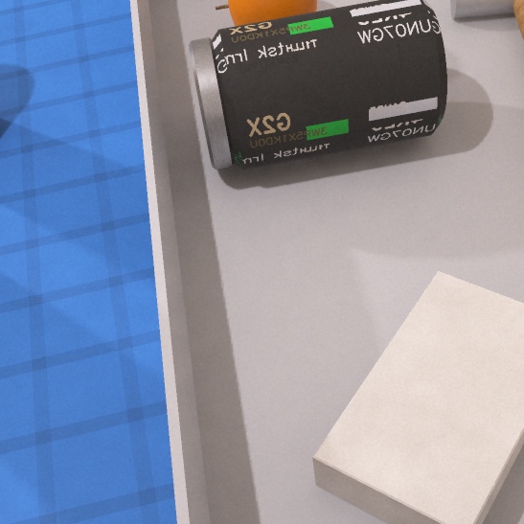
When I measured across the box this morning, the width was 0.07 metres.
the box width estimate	0.07 metres.
